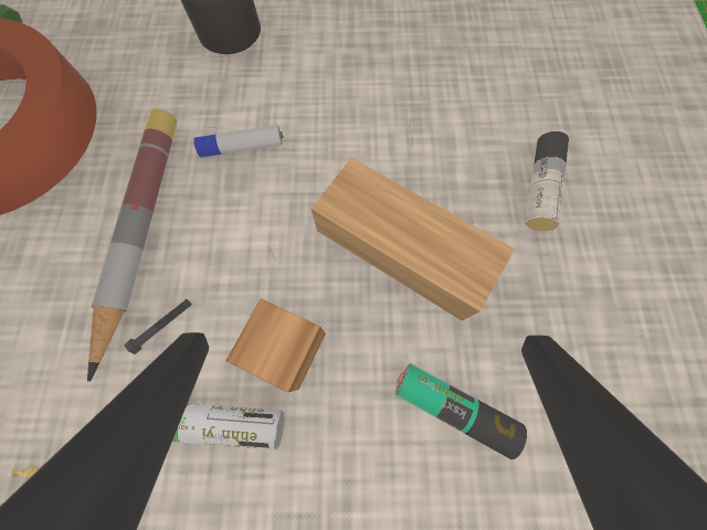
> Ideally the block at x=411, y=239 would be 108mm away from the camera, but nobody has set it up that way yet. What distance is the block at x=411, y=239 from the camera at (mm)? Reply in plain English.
The camera sees the block at x=411, y=239 at a depth of 140mm.
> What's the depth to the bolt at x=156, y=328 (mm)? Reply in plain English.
The bolt at x=156, y=328 has a depth from the camera of 149mm.
